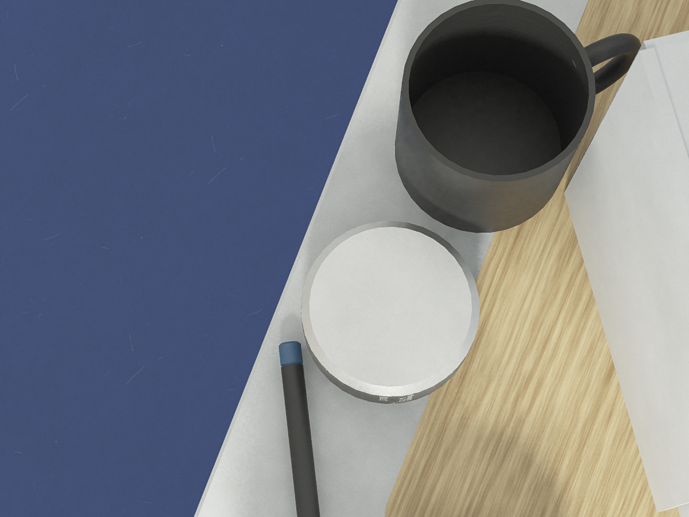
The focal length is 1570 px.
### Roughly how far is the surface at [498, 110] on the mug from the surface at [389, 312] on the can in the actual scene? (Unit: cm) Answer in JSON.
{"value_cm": 12.8}

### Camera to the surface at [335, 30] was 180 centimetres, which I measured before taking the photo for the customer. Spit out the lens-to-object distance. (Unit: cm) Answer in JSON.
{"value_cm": 180}

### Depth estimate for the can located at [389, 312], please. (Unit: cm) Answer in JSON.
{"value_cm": 74.4}

